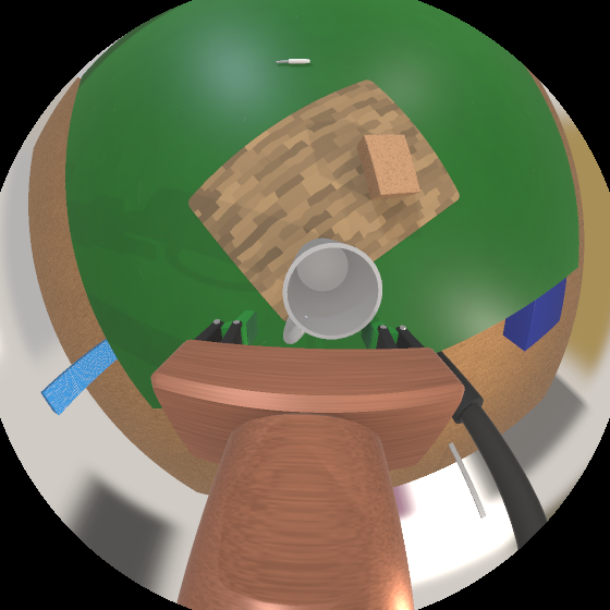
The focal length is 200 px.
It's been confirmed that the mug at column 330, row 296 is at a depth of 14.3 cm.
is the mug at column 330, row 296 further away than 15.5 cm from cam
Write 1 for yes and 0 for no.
0
